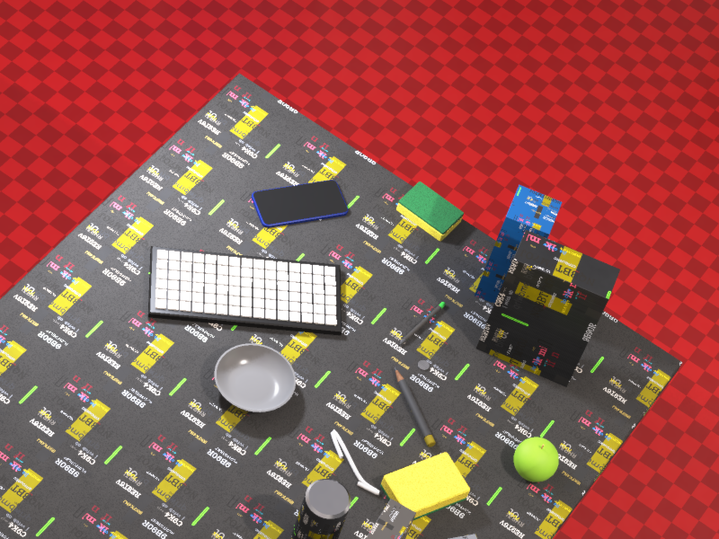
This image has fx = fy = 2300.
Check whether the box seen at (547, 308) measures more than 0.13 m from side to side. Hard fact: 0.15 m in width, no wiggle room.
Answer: yes
